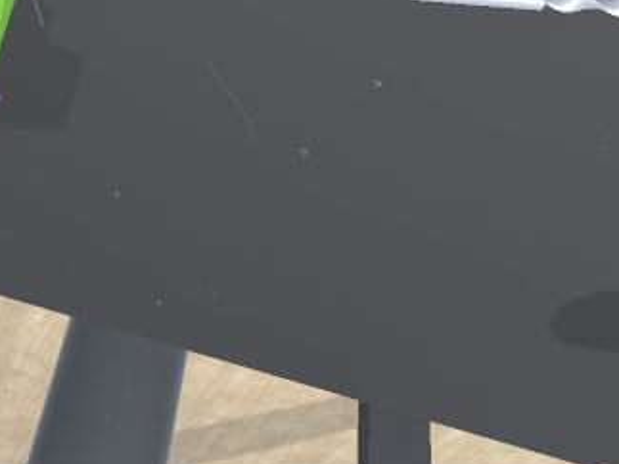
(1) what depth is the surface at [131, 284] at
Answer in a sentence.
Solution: The surface at [131, 284] has a depth from the camera of 0.22 metres.
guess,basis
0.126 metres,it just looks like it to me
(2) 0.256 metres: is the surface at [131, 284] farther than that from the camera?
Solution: no
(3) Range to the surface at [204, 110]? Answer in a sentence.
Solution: The z-distance from the camera to the surface at [204, 110] is 0.165 metres.
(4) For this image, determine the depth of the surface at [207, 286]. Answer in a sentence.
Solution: The z-distance from the camera to the surface at [207, 286] is 0.219 metres.
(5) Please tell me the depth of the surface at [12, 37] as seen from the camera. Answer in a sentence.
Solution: Along the camera's viewing axis, the surface at [12, 37] is 0.153 metres out.
